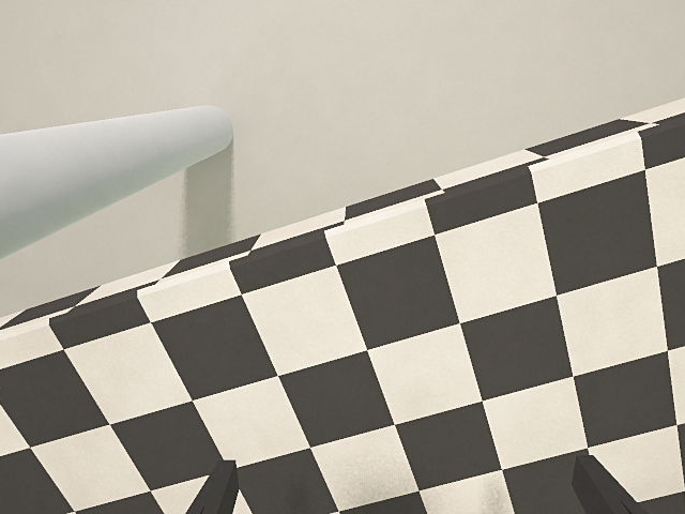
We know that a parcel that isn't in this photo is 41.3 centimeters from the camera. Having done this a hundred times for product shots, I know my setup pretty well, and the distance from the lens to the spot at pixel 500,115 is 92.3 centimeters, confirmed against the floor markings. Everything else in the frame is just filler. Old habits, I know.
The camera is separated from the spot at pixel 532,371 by 18.4 centimeters.
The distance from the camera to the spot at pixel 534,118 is 92.3 centimeters.
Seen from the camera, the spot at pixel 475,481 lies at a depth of 20.3 centimeters.
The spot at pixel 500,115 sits 92.3 centimeters from the camera.
